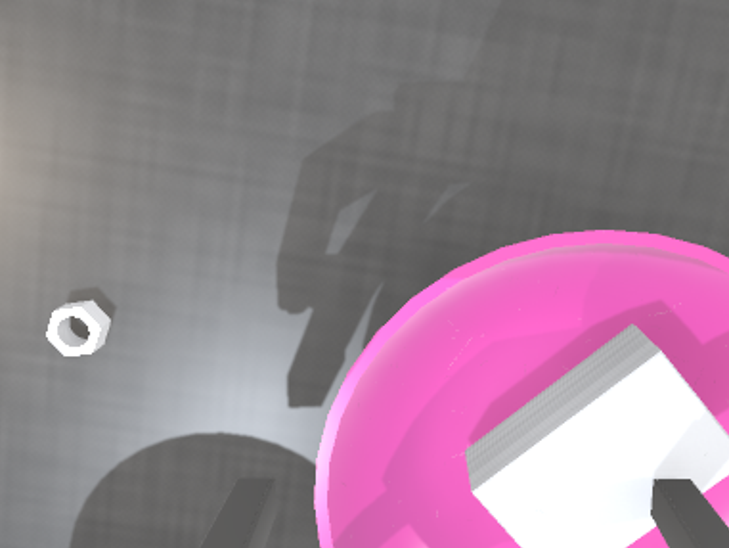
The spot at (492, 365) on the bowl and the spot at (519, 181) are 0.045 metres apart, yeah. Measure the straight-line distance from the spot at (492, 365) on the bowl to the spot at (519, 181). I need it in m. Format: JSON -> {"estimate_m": 0.045}
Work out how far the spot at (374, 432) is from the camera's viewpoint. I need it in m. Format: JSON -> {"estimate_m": 0.158}
